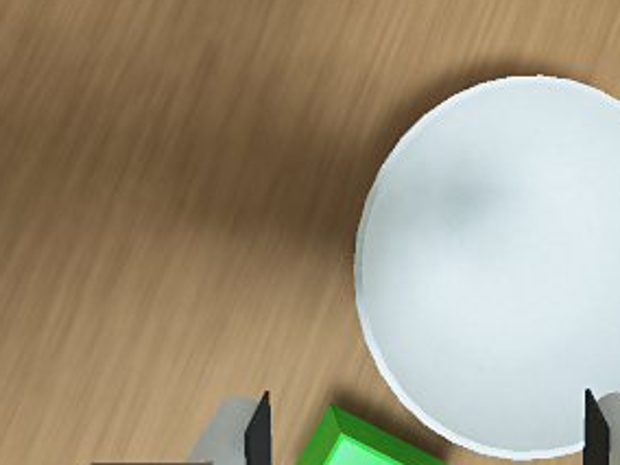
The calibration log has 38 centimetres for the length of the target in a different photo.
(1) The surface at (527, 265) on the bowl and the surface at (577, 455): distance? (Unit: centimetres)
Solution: ~10 centimetres
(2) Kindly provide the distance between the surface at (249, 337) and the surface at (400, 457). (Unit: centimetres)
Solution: ~8 centimetres
